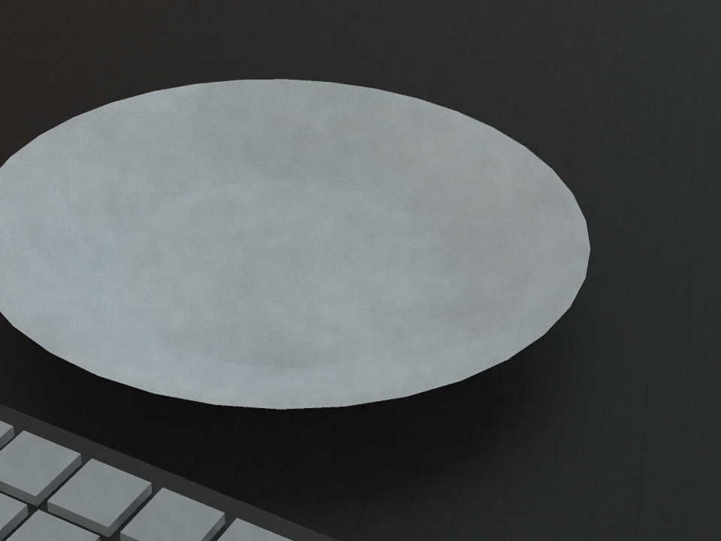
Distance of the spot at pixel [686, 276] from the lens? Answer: 16.5 inches.
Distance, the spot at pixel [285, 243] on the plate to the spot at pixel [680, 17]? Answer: 9.7 inches.
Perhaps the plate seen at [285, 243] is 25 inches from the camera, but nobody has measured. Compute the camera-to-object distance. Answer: 16.4 inches.
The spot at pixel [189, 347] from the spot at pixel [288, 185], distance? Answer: 3.5 inches.
